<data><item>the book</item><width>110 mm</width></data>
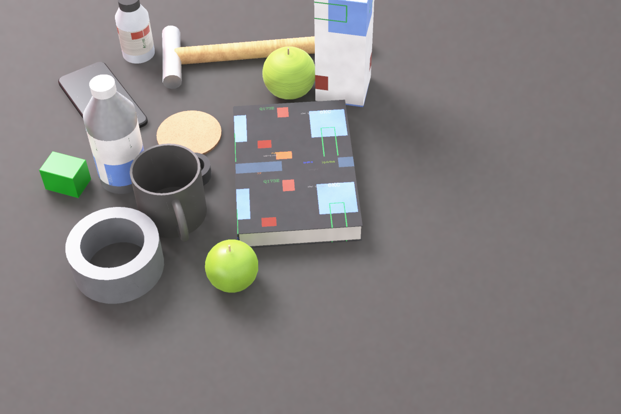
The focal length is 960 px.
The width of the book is 110 mm.
